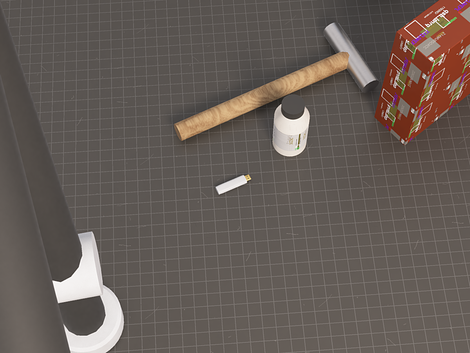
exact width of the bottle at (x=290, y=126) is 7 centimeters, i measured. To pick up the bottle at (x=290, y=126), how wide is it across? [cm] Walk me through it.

True size ~ 7.0 cm, as given
There's nothing to calculate: the width is 7.0 cm.
